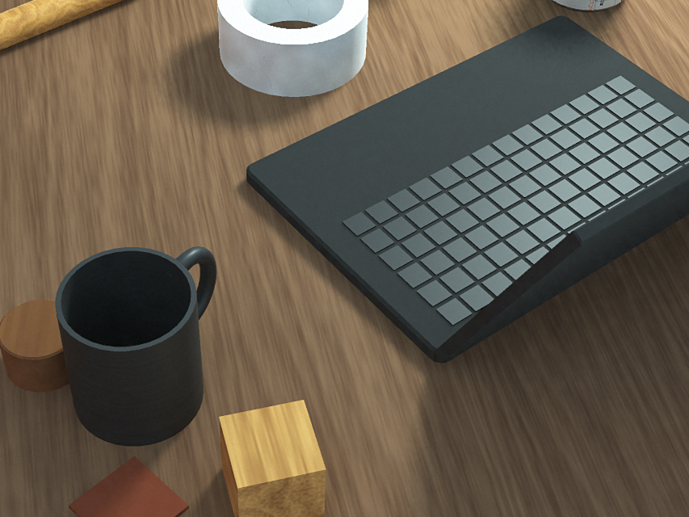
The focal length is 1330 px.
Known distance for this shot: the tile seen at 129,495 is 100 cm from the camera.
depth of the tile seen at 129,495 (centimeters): 100
